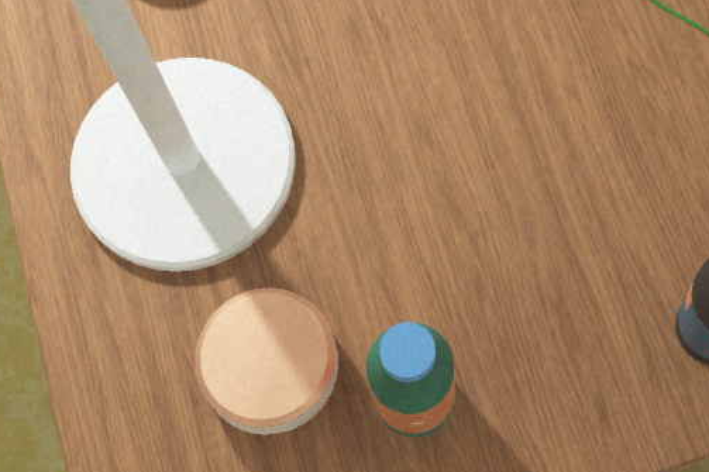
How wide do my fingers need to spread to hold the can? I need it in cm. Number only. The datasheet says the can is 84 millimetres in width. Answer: 8.4
